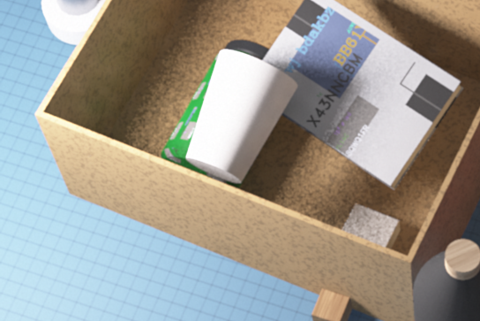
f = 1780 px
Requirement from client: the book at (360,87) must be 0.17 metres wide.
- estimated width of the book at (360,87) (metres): 0.12
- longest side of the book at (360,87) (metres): 0.18
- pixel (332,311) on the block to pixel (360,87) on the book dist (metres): 0.22
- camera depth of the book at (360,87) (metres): 1.78
